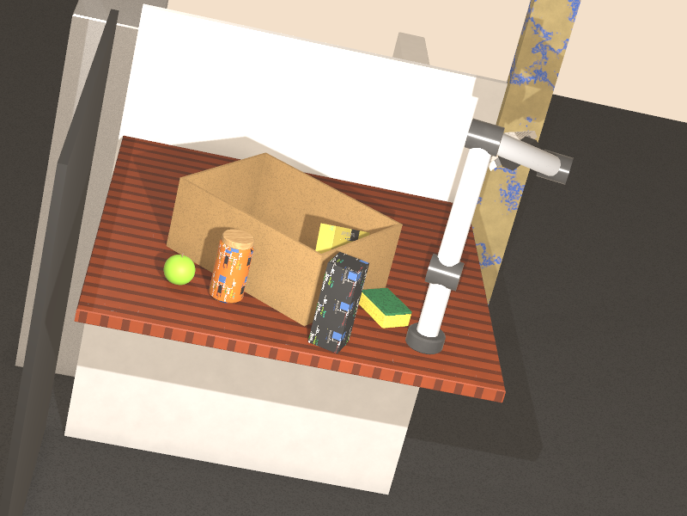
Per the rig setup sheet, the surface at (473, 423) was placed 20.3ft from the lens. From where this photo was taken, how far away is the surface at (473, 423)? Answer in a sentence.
The distance between the lens and the surface at (473, 423) is 20.3ft.
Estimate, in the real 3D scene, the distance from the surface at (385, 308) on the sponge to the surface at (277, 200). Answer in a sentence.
A straight line from the surface at (385, 308) on the sponge to the surface at (277, 200) would be 1.7ft long.
